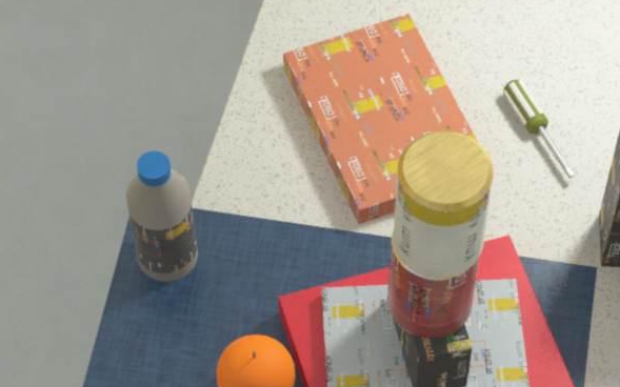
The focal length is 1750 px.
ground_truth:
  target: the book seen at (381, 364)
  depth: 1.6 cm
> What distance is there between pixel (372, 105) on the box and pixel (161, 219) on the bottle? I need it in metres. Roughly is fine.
About 0.3 m
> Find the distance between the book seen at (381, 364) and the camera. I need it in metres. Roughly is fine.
That 1.6 cm doesn't fit this picture. I'd estimate 1.6 m.
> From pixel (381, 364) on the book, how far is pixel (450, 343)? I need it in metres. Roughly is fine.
About 0.1 m
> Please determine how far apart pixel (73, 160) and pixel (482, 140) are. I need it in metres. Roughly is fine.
About 1 m
